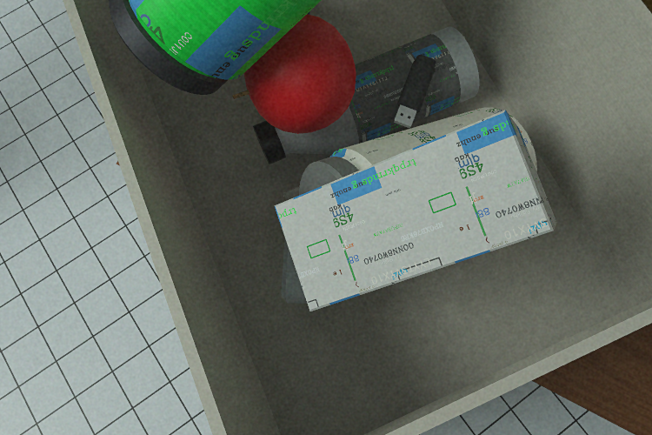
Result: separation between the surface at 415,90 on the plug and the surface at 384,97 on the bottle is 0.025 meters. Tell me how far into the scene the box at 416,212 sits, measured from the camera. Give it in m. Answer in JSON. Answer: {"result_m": 0.256}
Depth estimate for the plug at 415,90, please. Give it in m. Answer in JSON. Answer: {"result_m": 0.455}
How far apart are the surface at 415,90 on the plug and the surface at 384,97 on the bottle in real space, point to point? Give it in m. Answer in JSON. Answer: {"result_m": 0.025}
